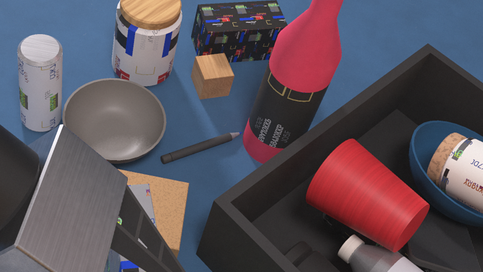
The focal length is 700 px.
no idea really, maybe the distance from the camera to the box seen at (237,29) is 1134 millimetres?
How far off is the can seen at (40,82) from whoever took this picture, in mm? 835 mm
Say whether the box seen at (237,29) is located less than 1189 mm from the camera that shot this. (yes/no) yes
